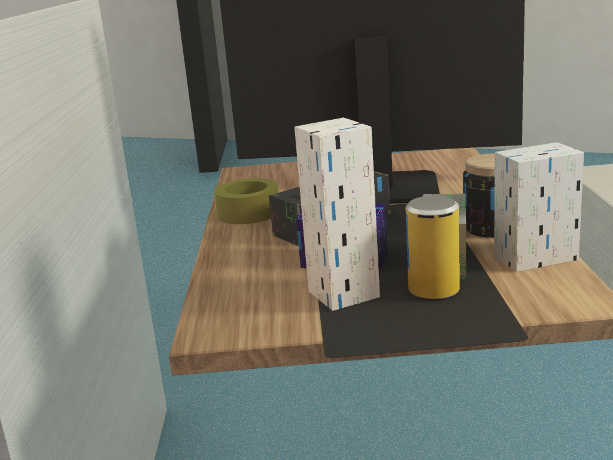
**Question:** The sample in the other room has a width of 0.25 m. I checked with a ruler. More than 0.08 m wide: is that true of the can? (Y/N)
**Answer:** N

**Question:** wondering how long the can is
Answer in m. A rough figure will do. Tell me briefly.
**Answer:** Somewhere around 0.13 m.

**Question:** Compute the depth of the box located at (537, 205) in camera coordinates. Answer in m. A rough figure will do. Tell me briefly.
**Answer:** Somewhere near 1.01 m.

